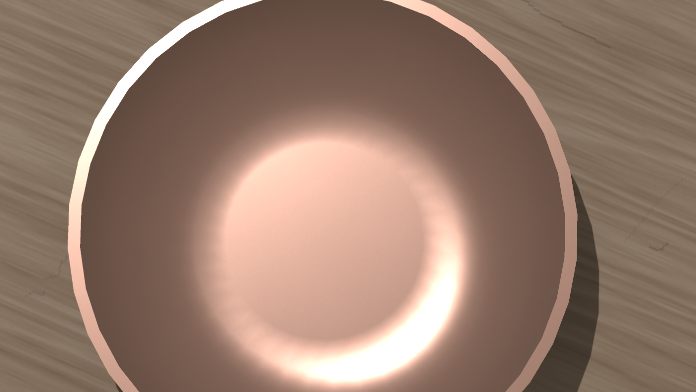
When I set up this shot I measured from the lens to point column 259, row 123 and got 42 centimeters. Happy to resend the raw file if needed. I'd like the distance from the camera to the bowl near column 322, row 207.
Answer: The camera is 41.8 centimeters from the bowl near column 322, row 207.
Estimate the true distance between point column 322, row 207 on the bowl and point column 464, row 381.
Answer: I get 4.1 centimeters.
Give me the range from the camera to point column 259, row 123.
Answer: I'll go with the given 42 centimeters.
